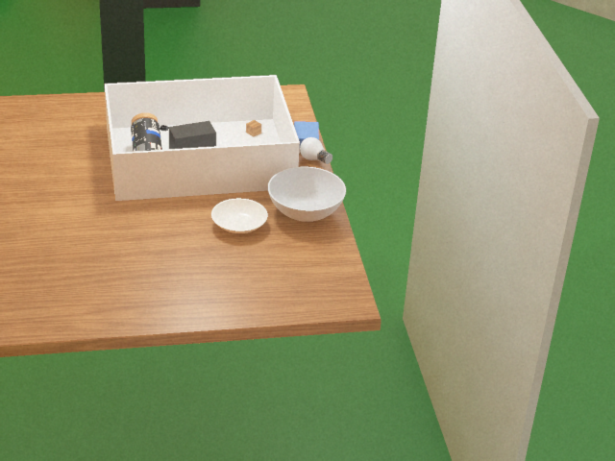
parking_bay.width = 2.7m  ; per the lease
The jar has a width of 0.06m.
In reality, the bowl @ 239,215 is 0.12m wide.
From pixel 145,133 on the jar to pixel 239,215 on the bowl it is 0.3m.
